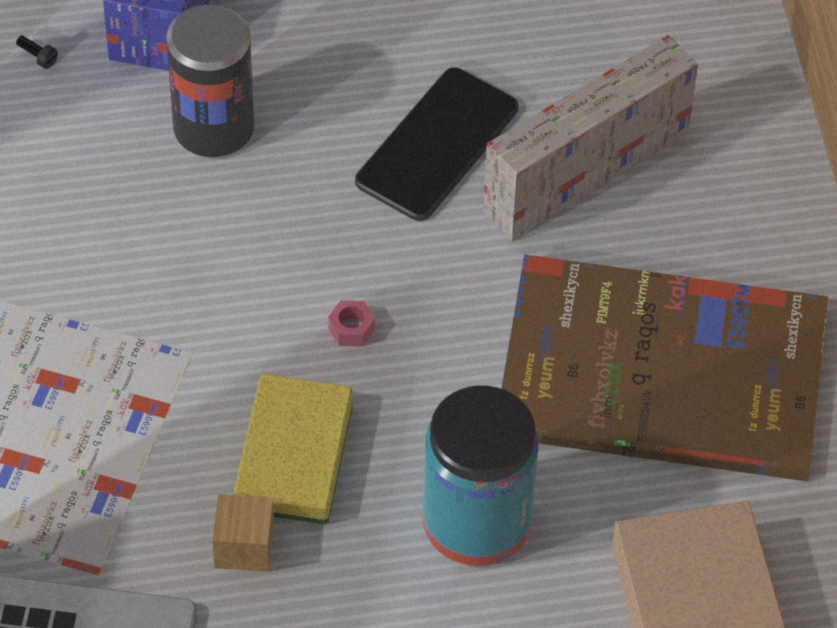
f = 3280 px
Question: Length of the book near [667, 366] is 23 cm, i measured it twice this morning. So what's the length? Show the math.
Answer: Real size = 23.0 cm (from the question)
No estimate is needed, so the answer is 23.0 cm.
